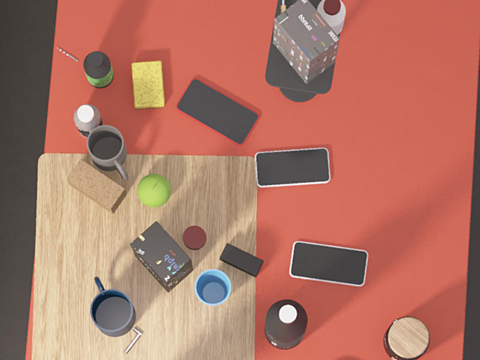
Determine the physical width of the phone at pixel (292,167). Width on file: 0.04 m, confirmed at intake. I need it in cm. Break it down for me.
True size = 4.0 cm (given)
There's nothing to calculate: the width is 4.0 cm.
